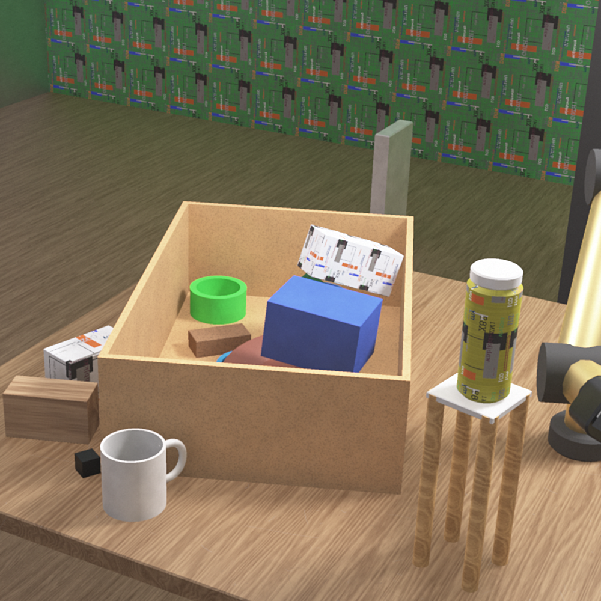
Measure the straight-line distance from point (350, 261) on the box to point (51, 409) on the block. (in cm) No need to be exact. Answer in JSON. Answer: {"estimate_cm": 51}
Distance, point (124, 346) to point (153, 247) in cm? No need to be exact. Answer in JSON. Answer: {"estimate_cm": 252}
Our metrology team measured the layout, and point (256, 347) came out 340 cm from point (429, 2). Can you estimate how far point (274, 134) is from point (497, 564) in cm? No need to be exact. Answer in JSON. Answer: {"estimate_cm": 411}
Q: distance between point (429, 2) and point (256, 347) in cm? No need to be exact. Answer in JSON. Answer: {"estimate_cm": 340}
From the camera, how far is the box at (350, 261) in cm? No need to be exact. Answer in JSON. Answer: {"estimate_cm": 179}
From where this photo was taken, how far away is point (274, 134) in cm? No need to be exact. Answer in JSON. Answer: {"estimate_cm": 535}
